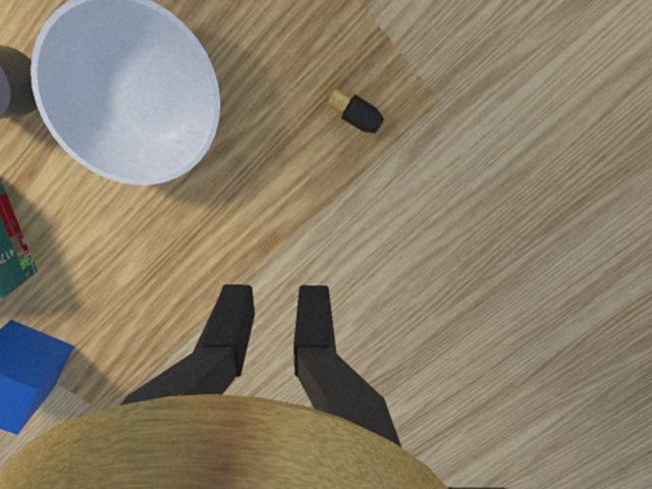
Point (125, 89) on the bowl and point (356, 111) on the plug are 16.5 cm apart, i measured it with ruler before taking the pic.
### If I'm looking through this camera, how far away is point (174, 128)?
31.2 cm.

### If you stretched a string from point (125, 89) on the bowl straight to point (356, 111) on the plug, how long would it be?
16.5 cm.

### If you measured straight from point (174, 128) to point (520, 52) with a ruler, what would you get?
26 cm.

